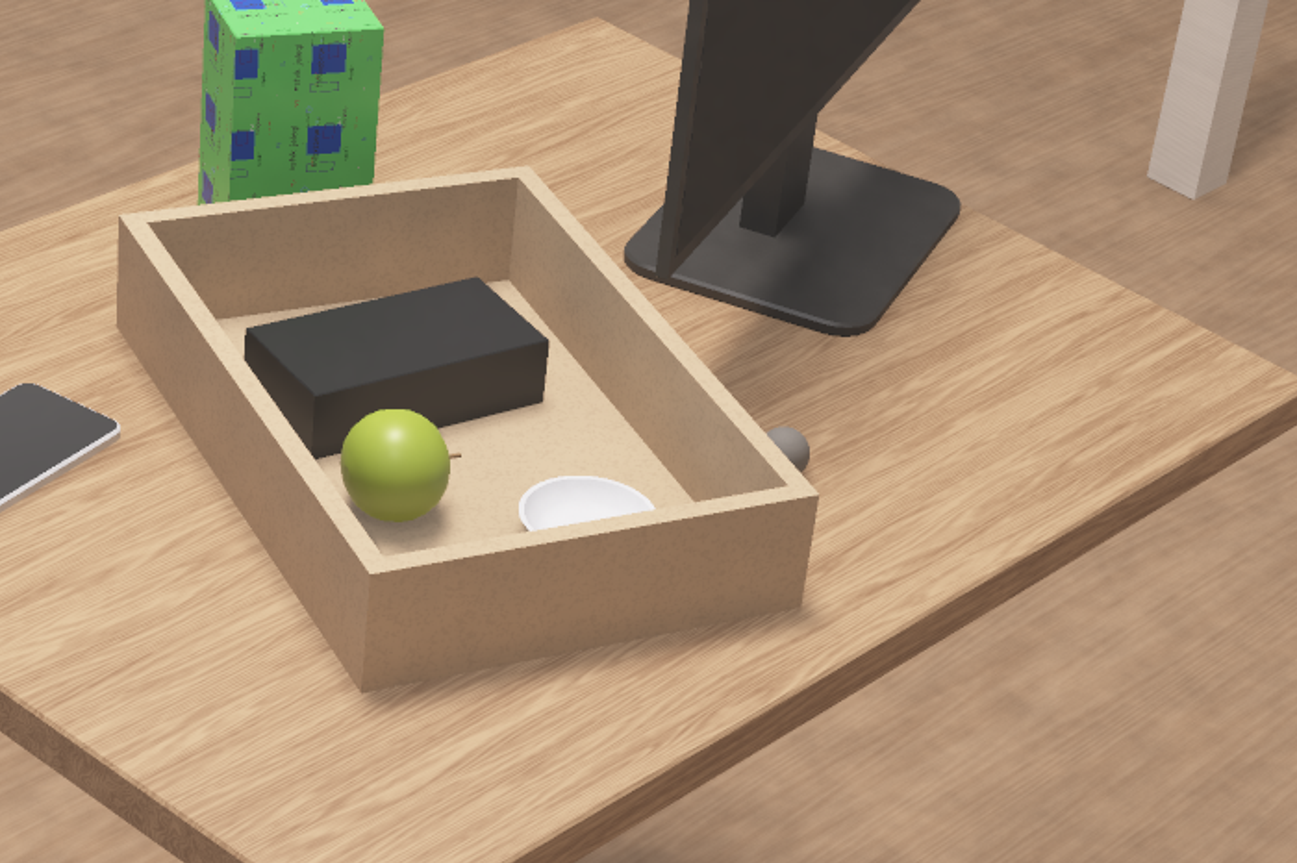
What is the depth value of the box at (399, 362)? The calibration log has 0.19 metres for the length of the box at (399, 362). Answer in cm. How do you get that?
Actual size ≈ 19.0 cm (your figure)
Endpoints: (270, 396), (541, 335)
Size in pixels = √((541 - 270)² + (396 - 335)²) = 278 px
Focal length ≈ 3430 px
Distance from the camera = focal length × actual size / size in pixels = 3430 × 19.0 / 278 = 234.4 cm
